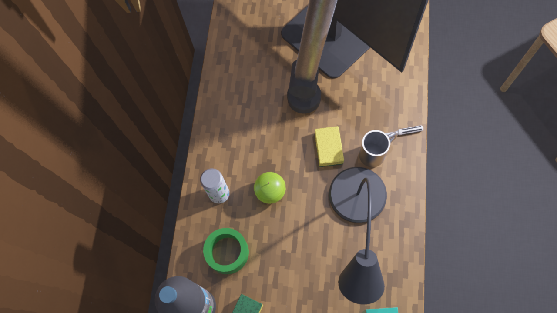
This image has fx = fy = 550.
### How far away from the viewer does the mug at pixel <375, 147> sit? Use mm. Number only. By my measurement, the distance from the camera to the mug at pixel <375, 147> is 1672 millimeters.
1672

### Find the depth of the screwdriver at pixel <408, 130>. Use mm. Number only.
1671

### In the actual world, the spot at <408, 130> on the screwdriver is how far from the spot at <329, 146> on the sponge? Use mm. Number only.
251

